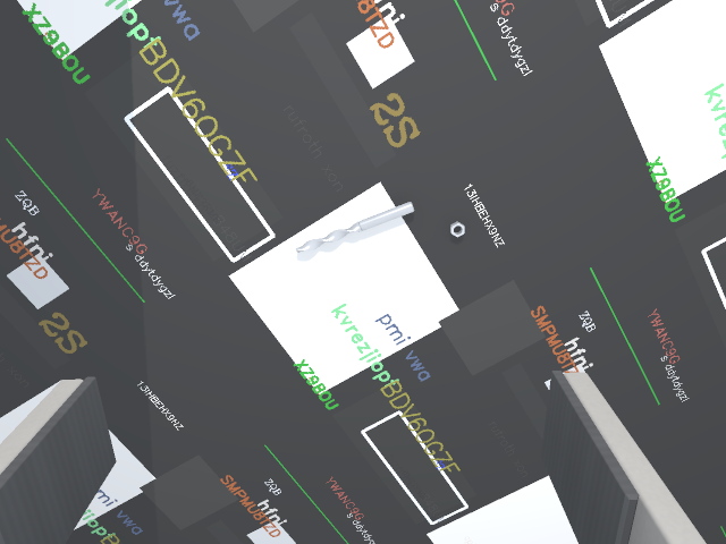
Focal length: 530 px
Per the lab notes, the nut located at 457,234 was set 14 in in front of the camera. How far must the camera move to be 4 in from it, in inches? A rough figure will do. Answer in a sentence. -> Going by the figure you gave, it's 10 in.
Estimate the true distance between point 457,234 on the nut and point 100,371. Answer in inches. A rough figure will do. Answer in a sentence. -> I get 11 in.
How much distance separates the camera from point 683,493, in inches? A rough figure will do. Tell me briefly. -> Depth: 17 in.
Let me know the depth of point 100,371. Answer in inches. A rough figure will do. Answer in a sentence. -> The depth is 15 in.
